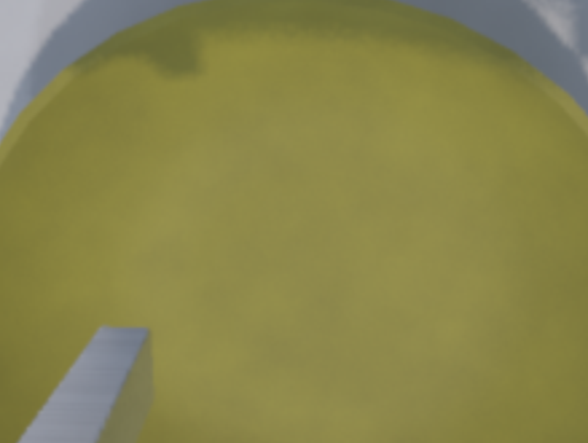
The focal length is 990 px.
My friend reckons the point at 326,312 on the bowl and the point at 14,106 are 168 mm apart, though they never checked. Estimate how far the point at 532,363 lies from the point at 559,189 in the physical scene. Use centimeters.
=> 5.5 cm
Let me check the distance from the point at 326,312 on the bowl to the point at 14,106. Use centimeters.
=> 10.4 cm
